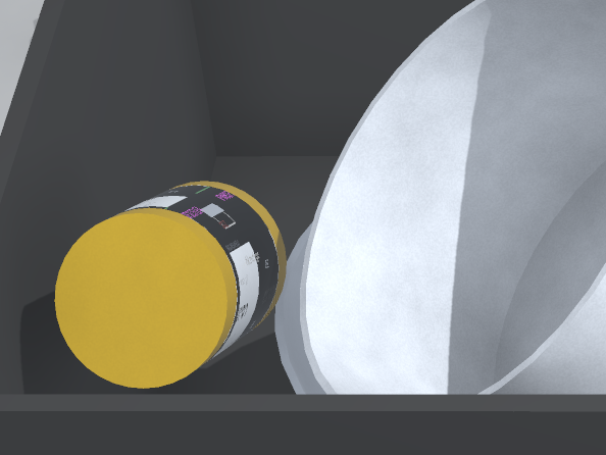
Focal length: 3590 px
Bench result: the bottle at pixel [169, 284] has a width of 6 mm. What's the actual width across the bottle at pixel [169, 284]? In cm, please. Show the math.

6 mm can't be right, so I'll go by the picture.
Distance ≈ 121.9 cm
Endpoints: (133, 207), (209, 359)
Apparent span = sqrt((209 - 133)^2 + (359 - 207)^2) = 170 px
Real span = distance * apparent span / focal length = 121.9 * 170 / 3590 = 5.8 cm
